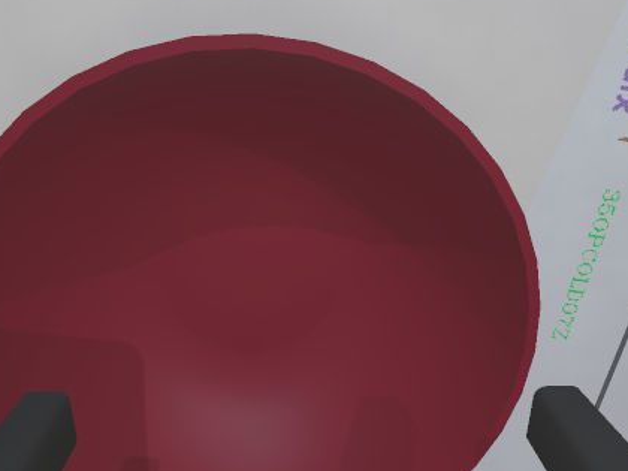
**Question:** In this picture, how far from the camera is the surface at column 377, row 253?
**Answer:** 17.6cm

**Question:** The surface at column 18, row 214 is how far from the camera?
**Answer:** 13.2cm

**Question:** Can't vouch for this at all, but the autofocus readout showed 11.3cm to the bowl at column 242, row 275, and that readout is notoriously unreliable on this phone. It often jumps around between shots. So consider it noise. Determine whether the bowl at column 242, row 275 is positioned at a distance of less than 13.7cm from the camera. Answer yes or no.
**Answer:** no

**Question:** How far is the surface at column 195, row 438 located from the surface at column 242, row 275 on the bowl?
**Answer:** 6cm

